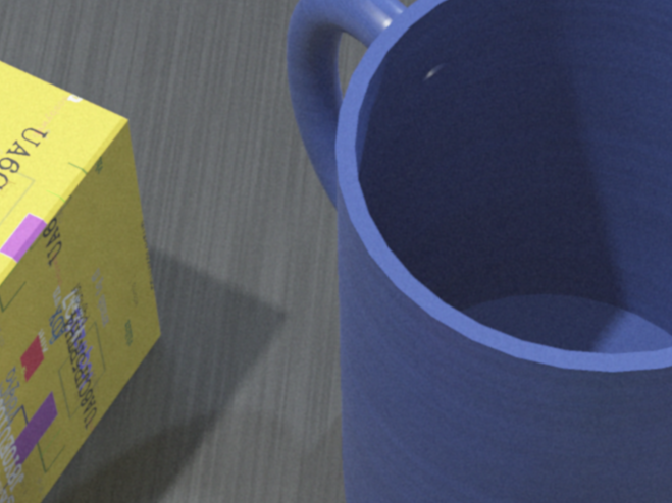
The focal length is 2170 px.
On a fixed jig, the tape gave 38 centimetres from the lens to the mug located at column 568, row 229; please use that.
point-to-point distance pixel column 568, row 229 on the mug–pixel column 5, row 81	10.2 centimetres
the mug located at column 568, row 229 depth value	38 centimetres
